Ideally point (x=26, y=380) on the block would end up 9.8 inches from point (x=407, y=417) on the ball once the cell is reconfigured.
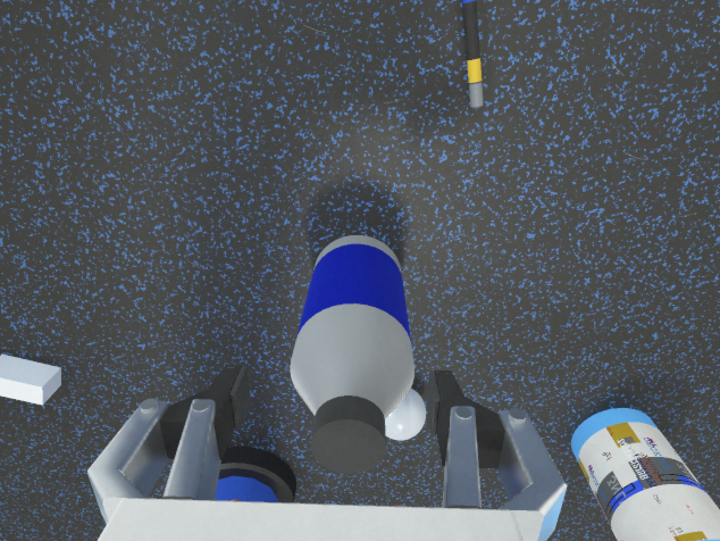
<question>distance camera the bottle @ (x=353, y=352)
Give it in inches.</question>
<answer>7.7 inches</answer>
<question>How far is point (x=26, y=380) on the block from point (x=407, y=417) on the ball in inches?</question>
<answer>11.1 inches</answer>
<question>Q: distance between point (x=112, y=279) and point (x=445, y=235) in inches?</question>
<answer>9.2 inches</answer>
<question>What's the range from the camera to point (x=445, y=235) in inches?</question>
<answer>11.6 inches</answer>
